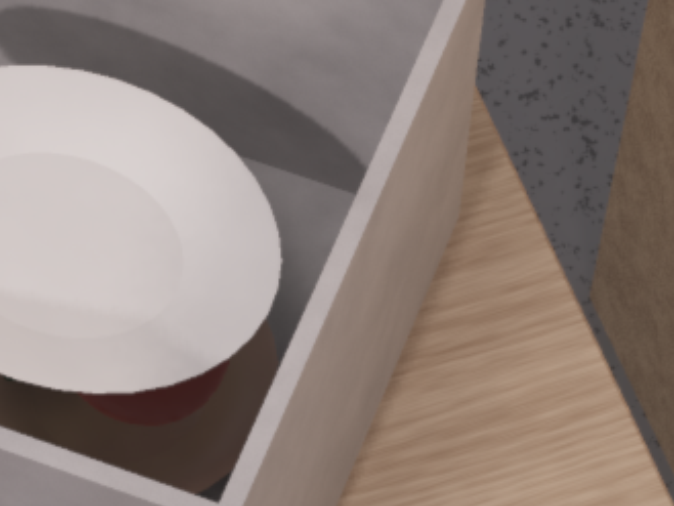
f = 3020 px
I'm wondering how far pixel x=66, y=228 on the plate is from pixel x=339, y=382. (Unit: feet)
0.5
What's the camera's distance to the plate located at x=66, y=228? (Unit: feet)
4.3
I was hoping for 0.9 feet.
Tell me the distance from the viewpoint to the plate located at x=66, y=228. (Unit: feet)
4.3
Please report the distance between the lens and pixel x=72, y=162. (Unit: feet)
4.4
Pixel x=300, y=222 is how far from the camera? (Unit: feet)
4.8
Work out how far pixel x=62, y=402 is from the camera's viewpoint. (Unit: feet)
4.6
